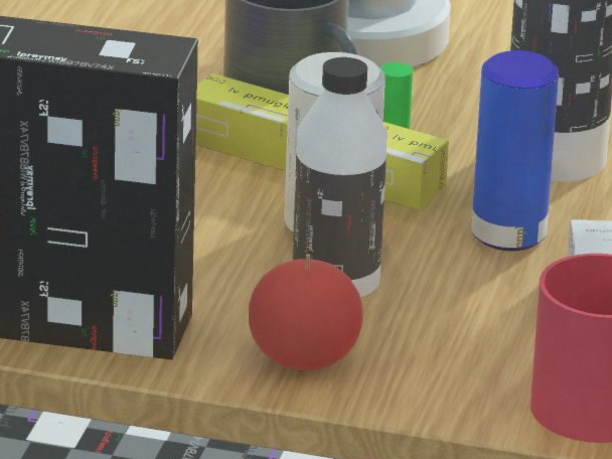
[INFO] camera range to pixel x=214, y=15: 9.3 feet.
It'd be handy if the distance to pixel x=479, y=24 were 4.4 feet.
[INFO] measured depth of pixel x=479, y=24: 9.3 feet.
